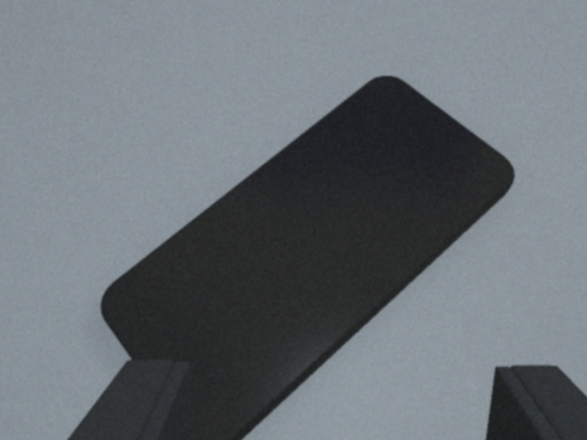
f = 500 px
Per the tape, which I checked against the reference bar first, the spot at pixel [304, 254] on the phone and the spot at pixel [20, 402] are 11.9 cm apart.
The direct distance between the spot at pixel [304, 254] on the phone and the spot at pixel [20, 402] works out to 11.9 cm.
